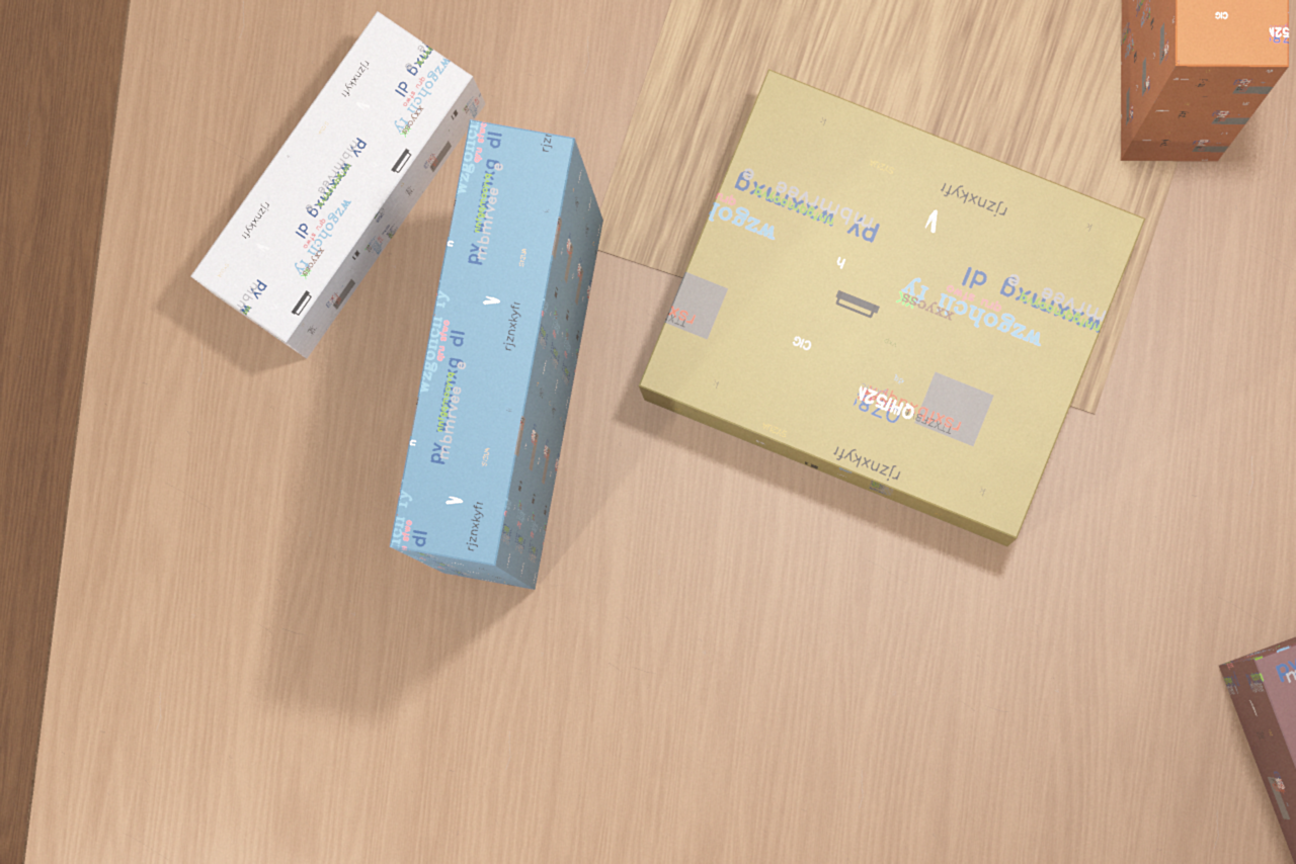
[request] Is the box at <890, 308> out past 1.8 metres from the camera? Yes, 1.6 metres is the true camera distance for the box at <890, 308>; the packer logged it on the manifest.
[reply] no
